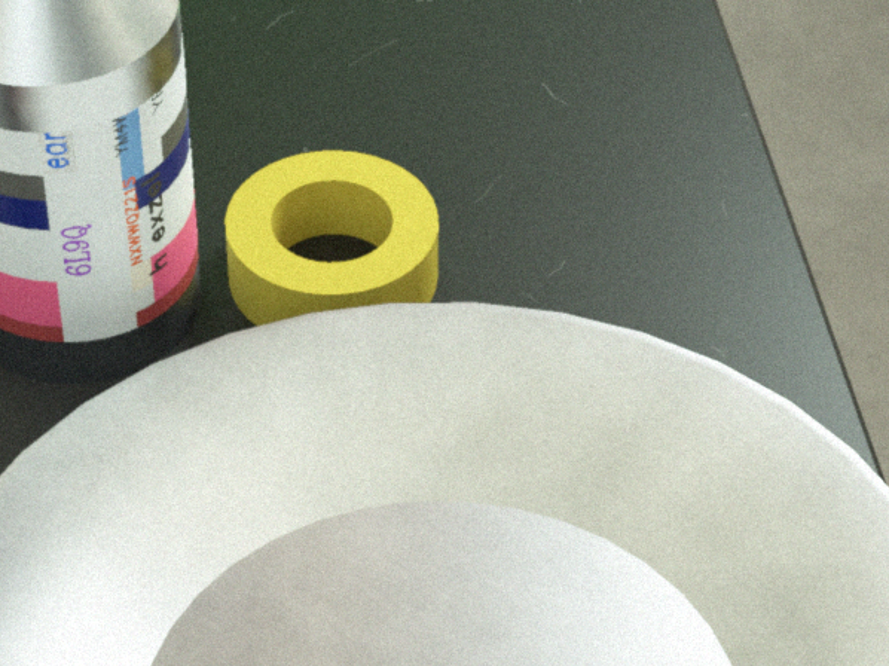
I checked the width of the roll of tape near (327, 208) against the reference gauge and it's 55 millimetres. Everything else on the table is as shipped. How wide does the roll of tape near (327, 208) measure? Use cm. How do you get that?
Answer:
Actual size = 5.5 cm (from the question)
There's nothing to calculate: the width is 5.5 cm.
